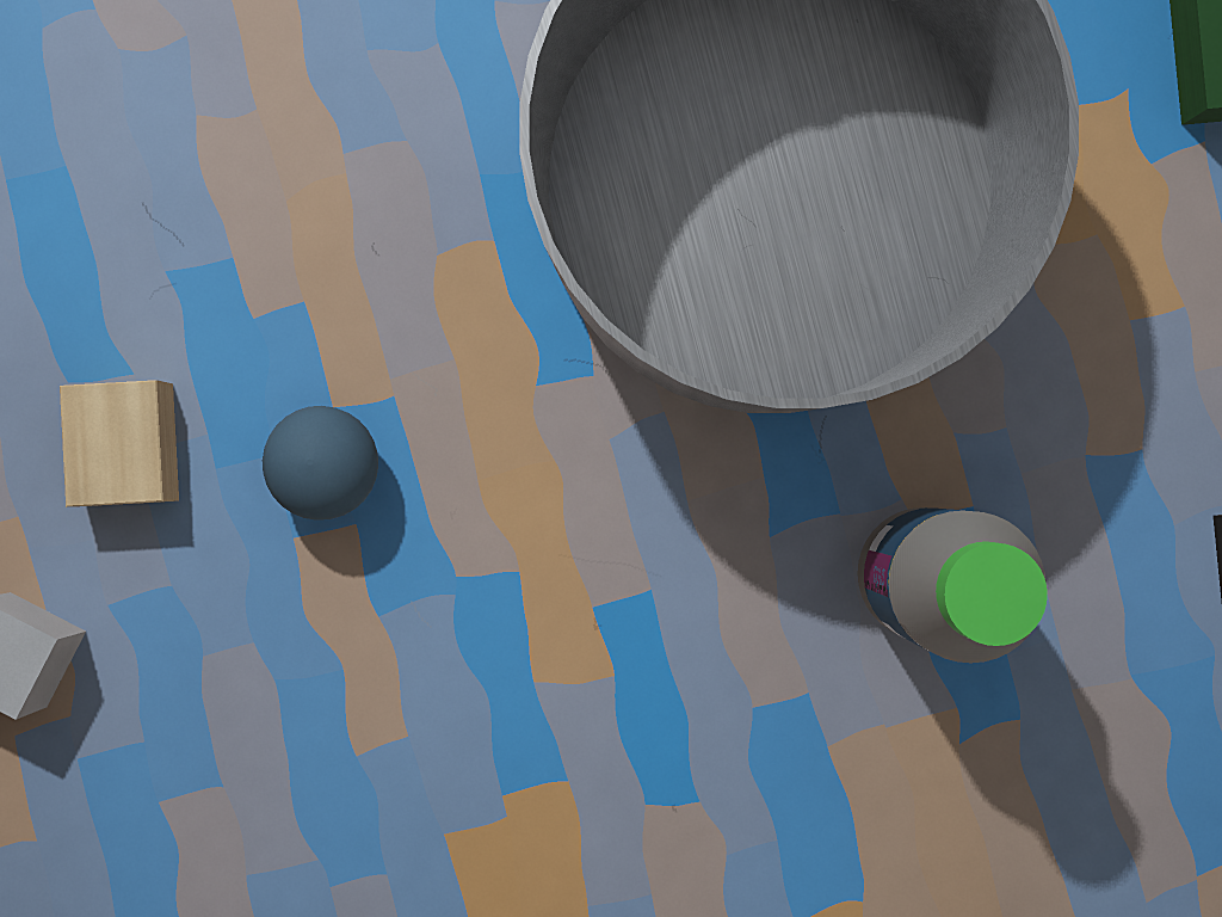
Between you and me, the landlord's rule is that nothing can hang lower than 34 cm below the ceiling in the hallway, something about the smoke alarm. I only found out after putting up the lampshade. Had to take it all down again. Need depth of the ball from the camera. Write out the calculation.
Real size ≈ 3.9 cm
Opposite edges: (263, 463), (377, 463)
Apparent size = 377 − 263 = 114 px
Focal length ≈ 1620 px
Depth = focal length × real size ÷ apparent size = 1620 × 3.9 ÷ 114 = 55.4 cm
